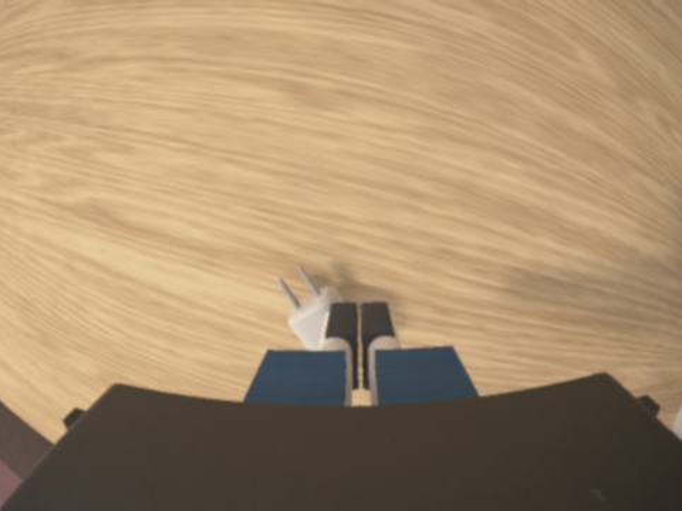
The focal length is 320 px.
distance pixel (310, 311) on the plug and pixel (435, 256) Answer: 73 mm
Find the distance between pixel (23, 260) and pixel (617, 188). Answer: 459 mm
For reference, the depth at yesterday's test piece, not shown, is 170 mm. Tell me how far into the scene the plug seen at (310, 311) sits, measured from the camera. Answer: 151 mm
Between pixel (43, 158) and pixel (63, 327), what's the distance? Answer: 135 mm
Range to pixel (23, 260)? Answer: 182 mm
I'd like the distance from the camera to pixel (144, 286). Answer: 180 mm
